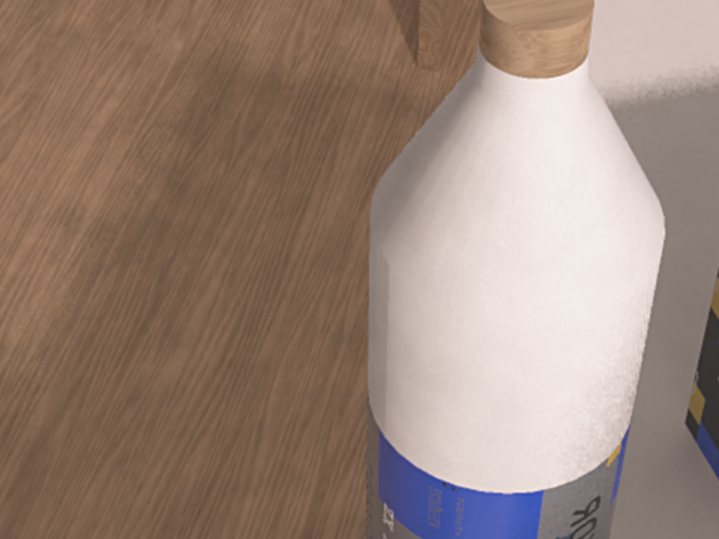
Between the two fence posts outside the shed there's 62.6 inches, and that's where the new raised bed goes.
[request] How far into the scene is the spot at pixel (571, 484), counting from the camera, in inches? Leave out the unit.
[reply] 20.7
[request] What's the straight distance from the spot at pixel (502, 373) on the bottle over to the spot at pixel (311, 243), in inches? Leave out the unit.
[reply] 67.1
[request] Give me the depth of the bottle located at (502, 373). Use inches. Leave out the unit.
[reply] 19
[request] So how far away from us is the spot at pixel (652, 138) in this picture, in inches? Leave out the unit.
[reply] 35
